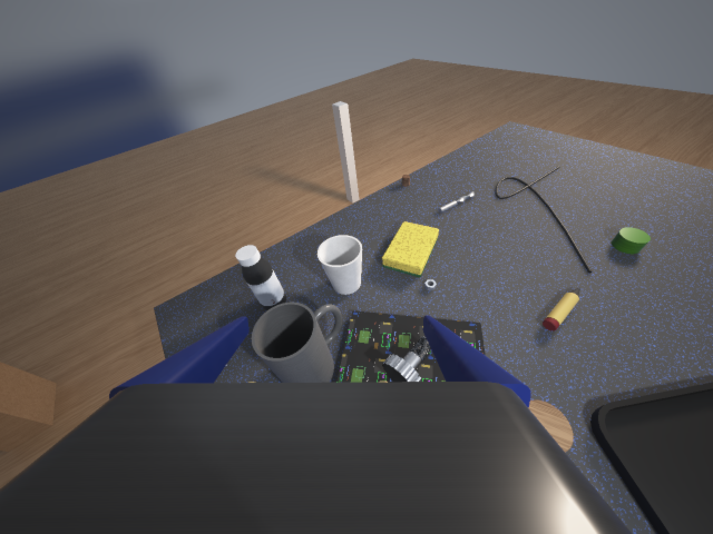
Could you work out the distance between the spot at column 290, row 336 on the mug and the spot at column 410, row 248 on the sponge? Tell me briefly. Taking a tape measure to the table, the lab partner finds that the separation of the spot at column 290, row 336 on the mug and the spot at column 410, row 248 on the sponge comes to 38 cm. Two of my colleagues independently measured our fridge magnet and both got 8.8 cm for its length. Straight line: 38 cm.
